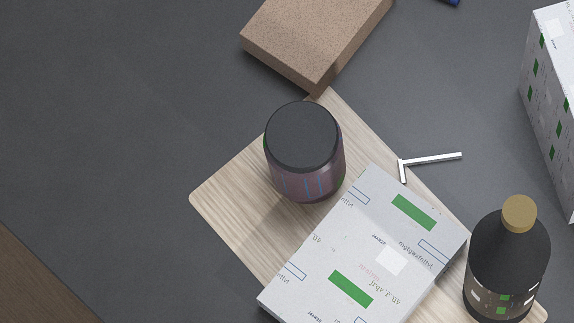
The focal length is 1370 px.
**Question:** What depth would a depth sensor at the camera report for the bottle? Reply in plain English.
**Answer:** 125cm.

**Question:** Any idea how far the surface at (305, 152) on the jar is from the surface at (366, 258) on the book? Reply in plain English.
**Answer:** I get 14cm.

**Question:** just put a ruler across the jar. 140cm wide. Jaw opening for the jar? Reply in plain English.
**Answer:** Roughly 8cm. The 140cm figure must have the wrong number or unit.

